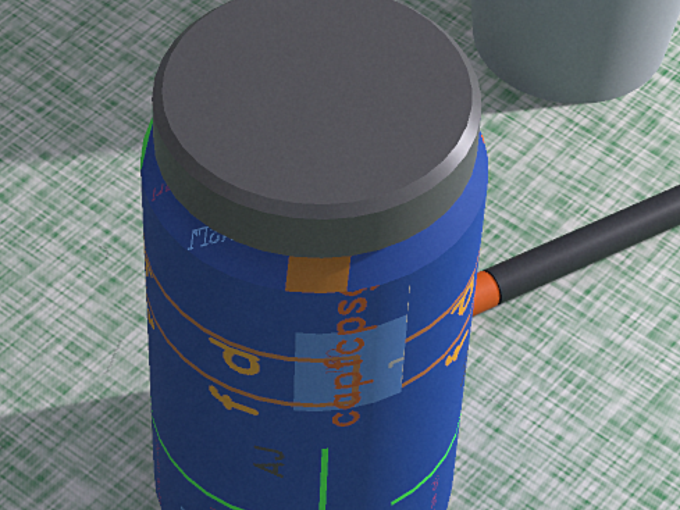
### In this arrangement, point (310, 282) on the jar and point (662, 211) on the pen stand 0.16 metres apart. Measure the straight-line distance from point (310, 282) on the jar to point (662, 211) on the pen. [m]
0.16 metres.

